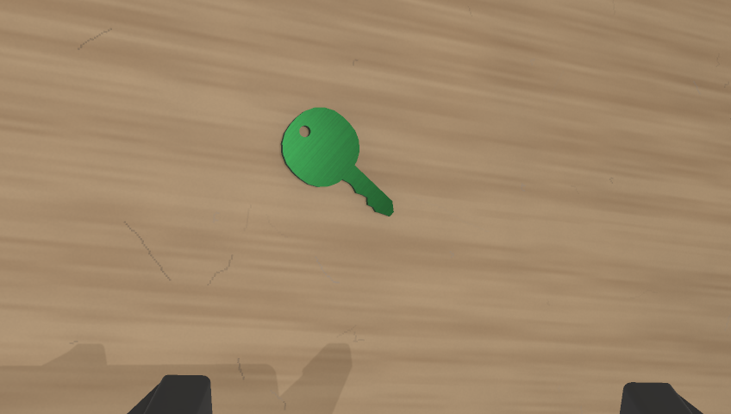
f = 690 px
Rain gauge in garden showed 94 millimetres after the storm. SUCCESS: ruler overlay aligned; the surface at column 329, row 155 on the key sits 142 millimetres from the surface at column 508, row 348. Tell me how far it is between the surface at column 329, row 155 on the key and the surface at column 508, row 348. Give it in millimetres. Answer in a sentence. Going straight from the surface at column 329, row 155 on the key to the surface at column 508, row 348 covers 142 millimetres.
